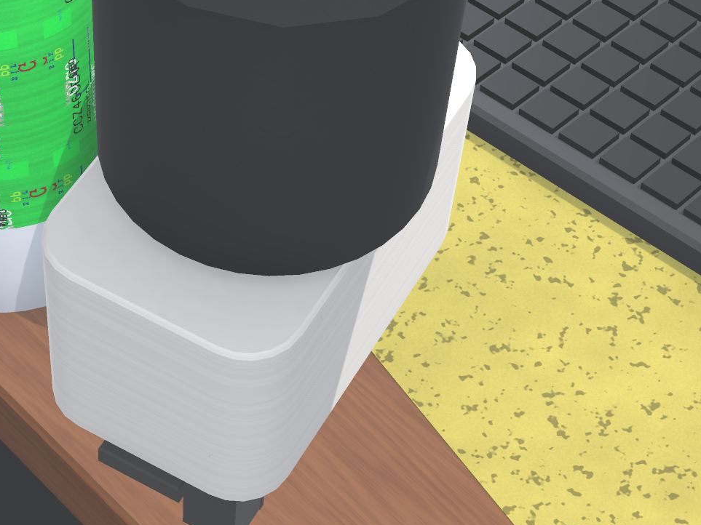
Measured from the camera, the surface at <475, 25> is 0.8 m away.
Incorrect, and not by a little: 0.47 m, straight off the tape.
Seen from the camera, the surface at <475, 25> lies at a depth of 0.47 m.
